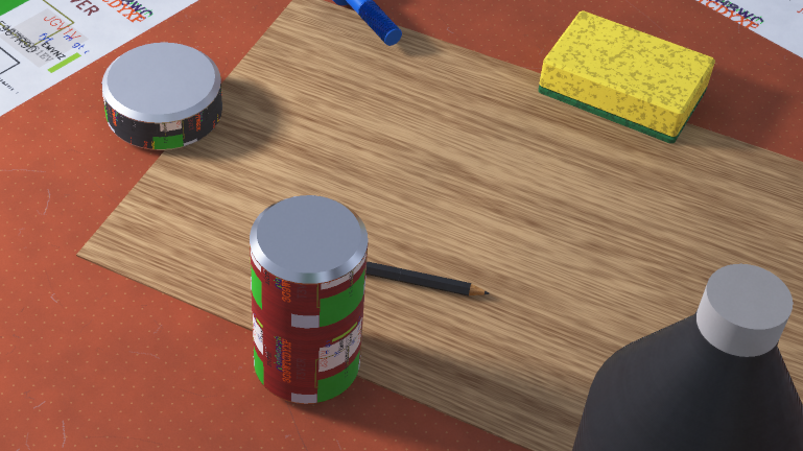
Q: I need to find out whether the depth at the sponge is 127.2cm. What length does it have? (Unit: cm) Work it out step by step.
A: Depth ≈ 97.1 cm
Edge pixels: (553, 47), (697, 103)
Apparent size = √((697 - 553)² + (103 - 47)²) = 155 px
Focal length ≈ 1350 px
Real size = depth · apparent size / focal length = 97.1 · 155 / 1350 = 11.1 cm
